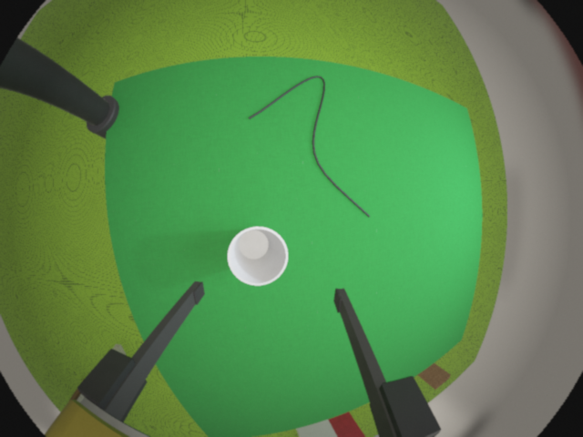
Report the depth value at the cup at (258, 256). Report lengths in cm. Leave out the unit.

38.2

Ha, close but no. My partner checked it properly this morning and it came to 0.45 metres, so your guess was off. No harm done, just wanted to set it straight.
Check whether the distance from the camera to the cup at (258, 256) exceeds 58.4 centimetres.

no

